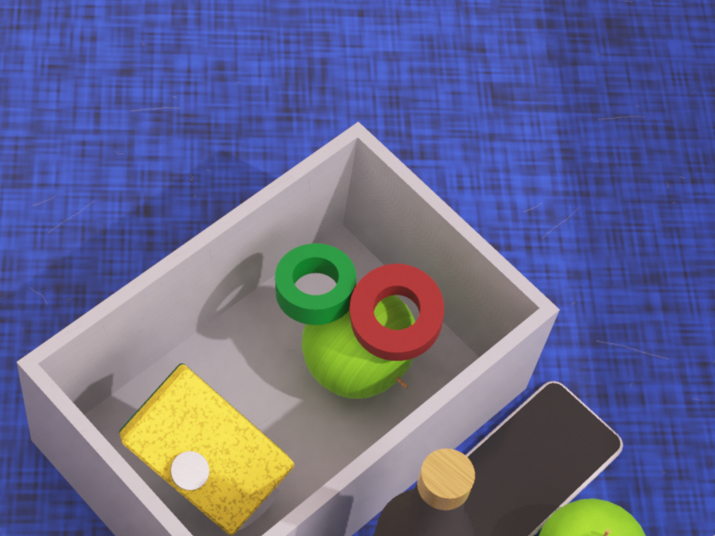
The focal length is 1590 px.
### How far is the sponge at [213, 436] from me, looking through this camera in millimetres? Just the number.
1030

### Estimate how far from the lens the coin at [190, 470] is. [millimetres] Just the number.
1022

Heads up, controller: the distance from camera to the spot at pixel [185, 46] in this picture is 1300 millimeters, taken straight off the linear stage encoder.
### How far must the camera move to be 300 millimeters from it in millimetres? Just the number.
1000

